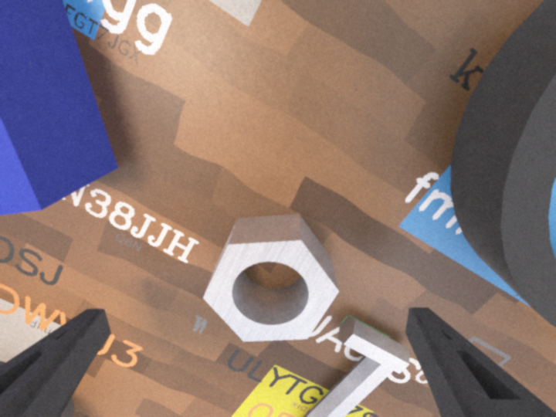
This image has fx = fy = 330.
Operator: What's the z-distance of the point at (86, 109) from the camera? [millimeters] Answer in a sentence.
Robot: The depth at the point at (86, 109) is 82 millimetres.
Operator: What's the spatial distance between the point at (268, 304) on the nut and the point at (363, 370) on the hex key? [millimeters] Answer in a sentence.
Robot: A string stretched from the point at (268, 304) on the nut to the point at (363, 370) on the hex key would measure 43 millimetres.
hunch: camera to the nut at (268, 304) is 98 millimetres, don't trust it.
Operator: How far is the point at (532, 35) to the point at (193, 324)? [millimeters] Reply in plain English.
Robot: Straight-line distance, the point at (532, 35) to the point at (193, 324): 124 millimetres.
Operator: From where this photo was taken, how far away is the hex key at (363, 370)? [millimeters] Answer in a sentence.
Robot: Relative to the camera, the hex key at (363, 370) sits at a depth of 112 millimetres.
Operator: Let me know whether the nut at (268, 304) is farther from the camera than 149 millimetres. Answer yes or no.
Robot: no
